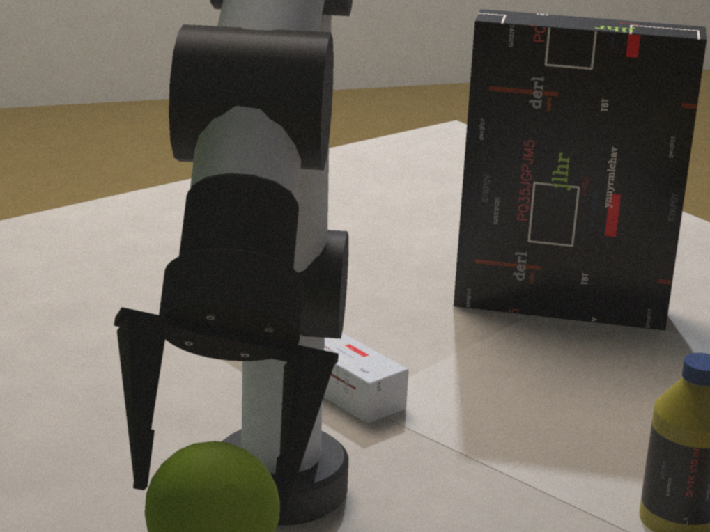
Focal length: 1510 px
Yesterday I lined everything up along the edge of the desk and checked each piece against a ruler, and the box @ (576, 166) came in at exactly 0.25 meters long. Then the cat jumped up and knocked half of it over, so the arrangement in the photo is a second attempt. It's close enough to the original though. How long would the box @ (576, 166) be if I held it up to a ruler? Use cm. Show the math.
Physical size = 25.0 cm, as given
No estimate is needed, so the answer is 25.0 cm.
